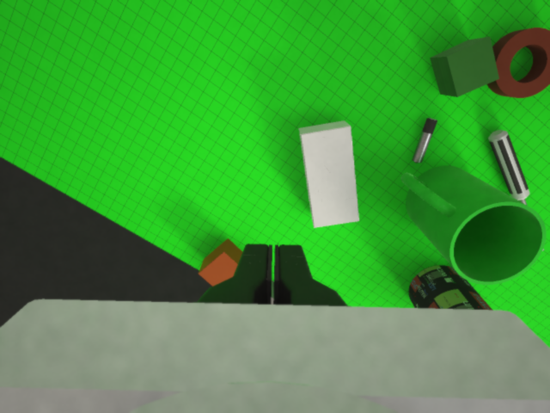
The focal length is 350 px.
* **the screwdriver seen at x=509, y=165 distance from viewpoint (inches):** 13.7
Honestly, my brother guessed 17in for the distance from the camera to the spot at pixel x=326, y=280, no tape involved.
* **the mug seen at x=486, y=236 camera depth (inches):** 13.5
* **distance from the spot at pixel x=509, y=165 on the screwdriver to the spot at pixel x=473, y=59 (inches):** 4.7
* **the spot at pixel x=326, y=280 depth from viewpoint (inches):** 16.6
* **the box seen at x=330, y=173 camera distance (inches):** 13.2
